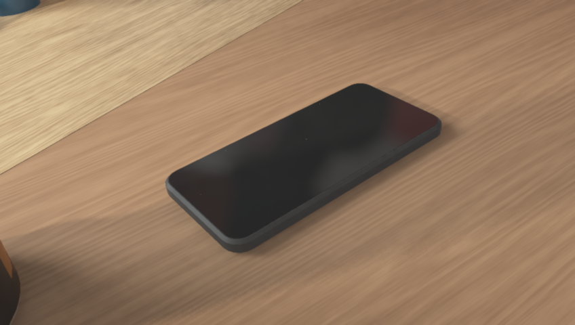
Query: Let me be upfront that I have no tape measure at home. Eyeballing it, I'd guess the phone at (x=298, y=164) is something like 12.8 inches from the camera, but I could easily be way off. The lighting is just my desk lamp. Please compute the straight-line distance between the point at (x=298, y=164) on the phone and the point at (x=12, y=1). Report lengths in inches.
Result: Measured in 3D, the distance from the point at (x=298, y=164) on the phone to the point at (x=12, y=1) is 14.5 inches.
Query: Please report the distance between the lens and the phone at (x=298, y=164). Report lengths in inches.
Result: The distance between the lens and the phone at (x=298, y=164) is 11 inches.
